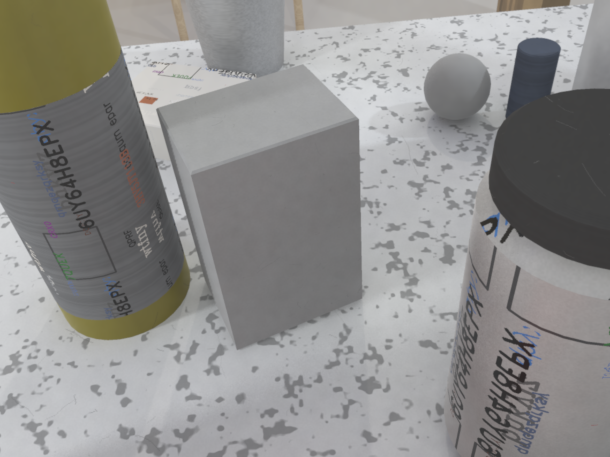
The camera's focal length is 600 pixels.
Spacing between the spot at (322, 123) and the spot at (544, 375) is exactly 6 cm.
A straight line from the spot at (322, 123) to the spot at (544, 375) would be 6 cm long.
